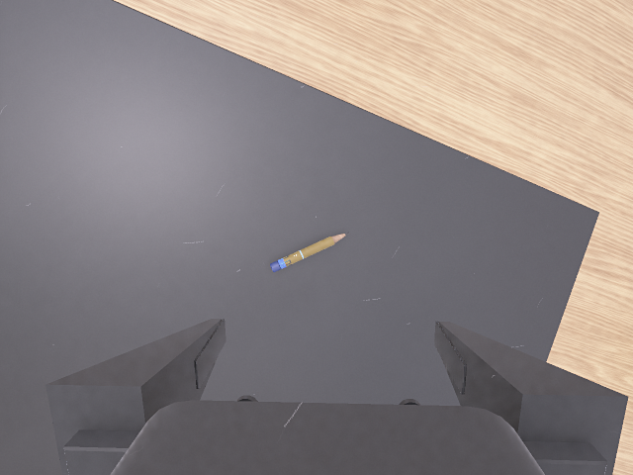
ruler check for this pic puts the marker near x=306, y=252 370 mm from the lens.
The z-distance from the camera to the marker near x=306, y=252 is 370 mm.
